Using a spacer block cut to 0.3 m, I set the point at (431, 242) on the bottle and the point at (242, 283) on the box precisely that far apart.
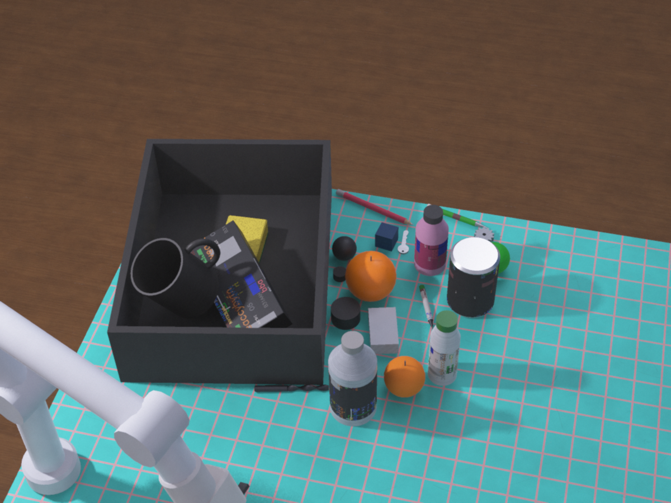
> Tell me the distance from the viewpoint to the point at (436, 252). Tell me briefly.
The depth at the point at (436, 252) is 1.79 m.
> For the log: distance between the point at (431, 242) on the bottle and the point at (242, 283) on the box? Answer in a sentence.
Between the point at (431, 242) on the bottle and the point at (242, 283) on the box, the distance is 0.3 m.
